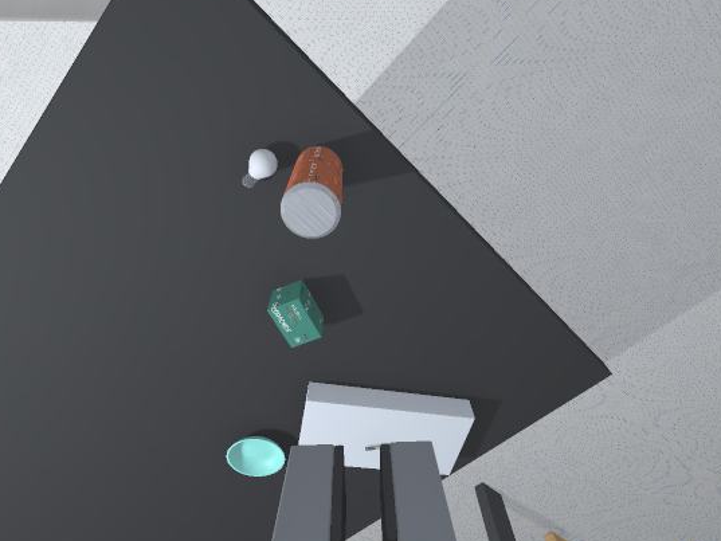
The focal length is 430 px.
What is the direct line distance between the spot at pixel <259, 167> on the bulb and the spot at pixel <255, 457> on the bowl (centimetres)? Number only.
50.8
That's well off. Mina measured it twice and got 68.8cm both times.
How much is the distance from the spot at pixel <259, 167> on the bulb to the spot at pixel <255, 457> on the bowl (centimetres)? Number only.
68.8
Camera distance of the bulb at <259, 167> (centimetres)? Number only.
63.1
